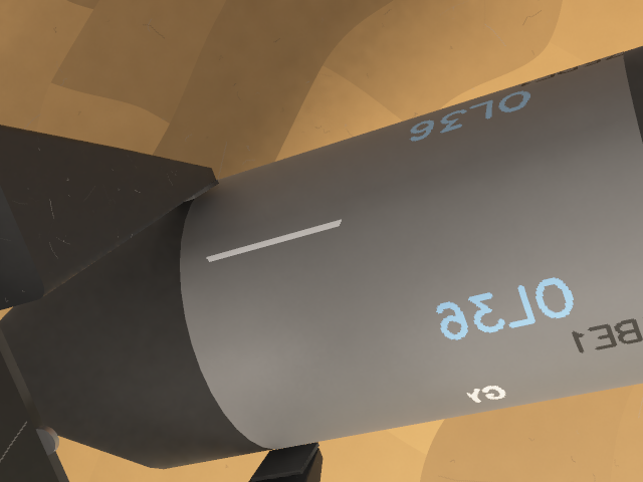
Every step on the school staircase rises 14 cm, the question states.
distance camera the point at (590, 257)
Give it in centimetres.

18.5

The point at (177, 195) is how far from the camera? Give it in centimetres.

21.1

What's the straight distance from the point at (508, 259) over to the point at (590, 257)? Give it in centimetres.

1.6

